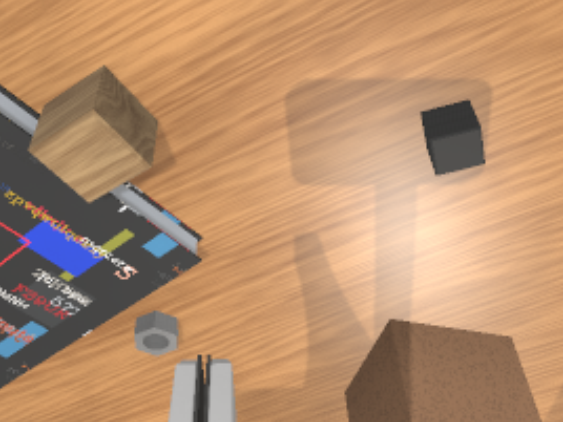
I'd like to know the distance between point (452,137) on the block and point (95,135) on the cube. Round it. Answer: It's about 12 cm.
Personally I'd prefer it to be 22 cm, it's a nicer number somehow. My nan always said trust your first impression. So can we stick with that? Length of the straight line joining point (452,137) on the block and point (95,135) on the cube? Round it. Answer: 12 cm
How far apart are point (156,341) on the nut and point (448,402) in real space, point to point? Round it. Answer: They're about 14 cm apart.
